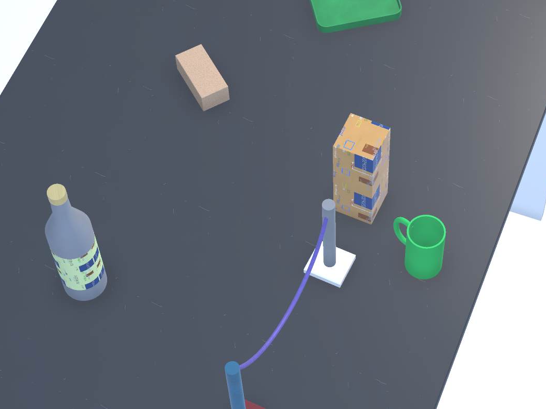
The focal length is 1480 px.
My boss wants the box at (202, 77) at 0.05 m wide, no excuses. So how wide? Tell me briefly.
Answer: 0.06 m, roughly.
